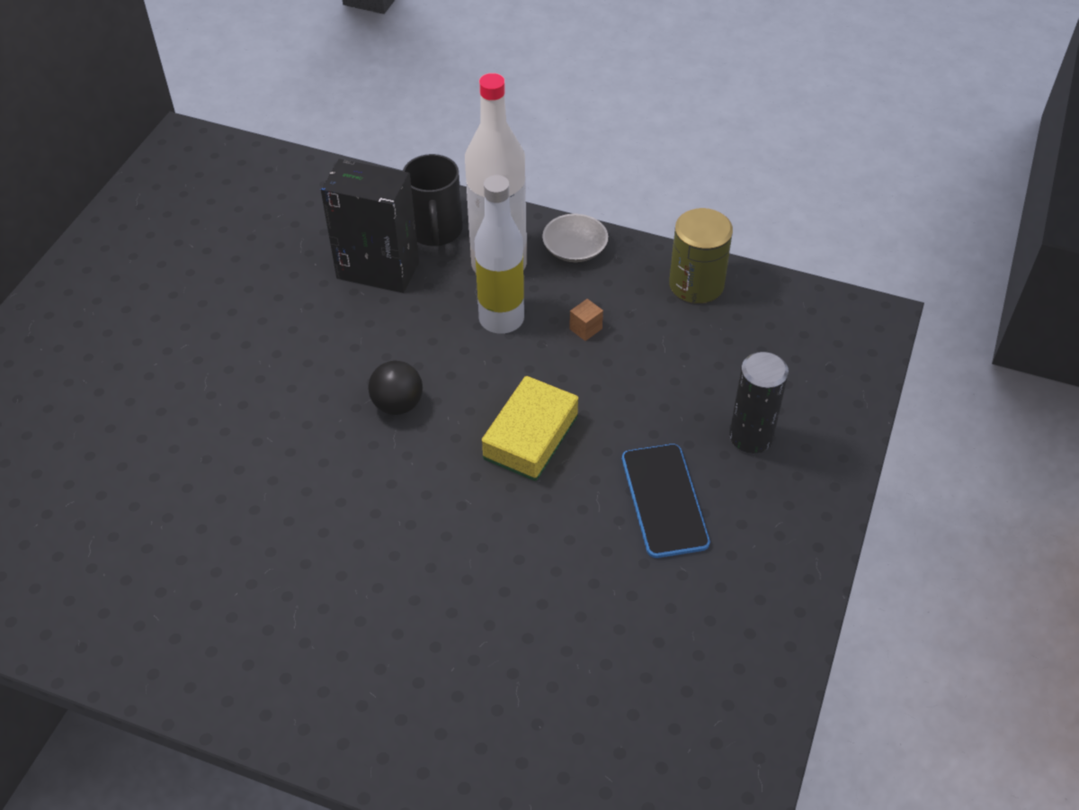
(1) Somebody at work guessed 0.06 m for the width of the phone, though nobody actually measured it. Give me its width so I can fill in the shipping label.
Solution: 0.07 m
